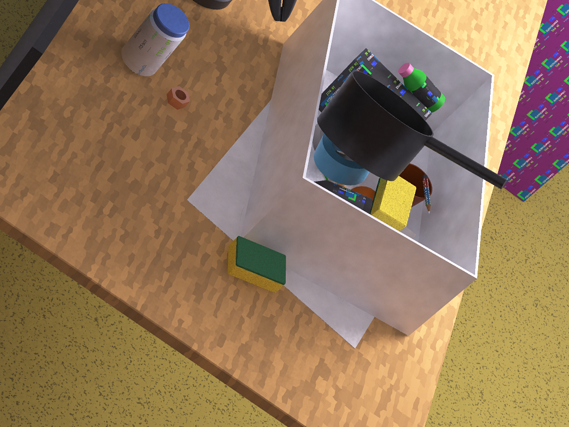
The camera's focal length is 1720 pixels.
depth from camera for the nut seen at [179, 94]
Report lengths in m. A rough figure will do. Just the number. 3.4
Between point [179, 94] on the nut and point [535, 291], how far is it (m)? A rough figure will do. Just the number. 2.2
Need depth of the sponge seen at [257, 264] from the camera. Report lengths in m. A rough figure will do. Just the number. 3.2
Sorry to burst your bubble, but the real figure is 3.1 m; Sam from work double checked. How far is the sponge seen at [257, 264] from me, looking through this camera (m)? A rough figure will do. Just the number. 3.1
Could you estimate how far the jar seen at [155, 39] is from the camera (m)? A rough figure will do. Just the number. 3.2
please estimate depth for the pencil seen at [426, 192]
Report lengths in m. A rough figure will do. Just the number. 3.4
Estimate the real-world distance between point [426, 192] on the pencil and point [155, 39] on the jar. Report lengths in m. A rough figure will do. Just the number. 0.6
